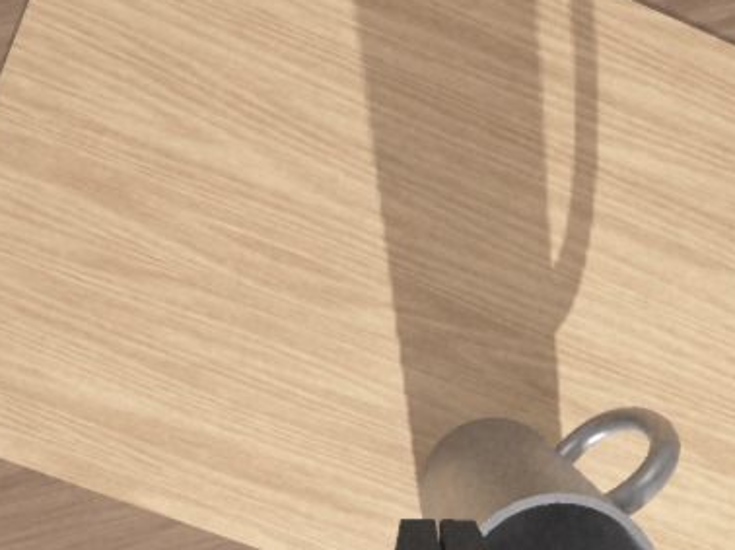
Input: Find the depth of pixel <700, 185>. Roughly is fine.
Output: about 0.29 m
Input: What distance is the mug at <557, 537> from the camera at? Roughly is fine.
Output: about 0.28 m
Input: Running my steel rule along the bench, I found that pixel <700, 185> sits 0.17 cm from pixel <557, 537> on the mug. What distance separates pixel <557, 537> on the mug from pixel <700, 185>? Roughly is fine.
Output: About 0.17 m, going by the photo. Is 0.17 cm a typo?
